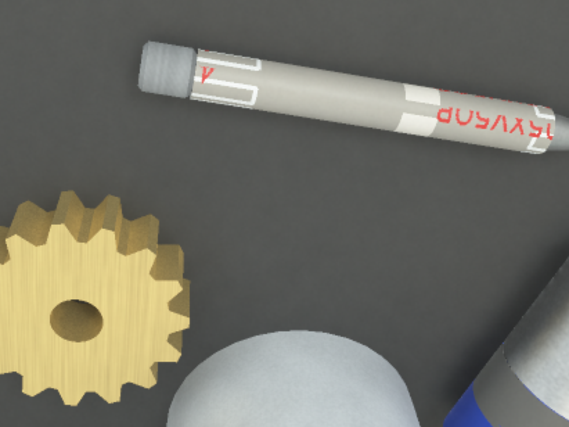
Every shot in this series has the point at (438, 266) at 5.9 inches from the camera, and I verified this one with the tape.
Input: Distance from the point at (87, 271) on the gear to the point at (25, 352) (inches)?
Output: 0.8 inches
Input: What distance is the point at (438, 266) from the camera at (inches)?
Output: 5.9 inches
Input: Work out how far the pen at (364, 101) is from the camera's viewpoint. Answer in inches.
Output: 4.9 inches
